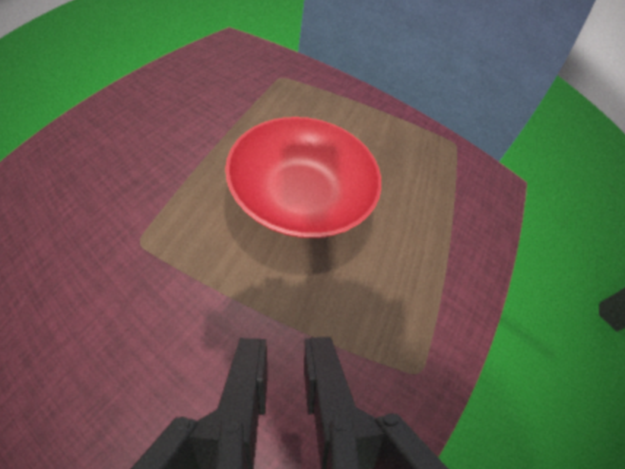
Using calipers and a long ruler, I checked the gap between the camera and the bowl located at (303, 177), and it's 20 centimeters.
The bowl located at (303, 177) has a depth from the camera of 20 centimeters.
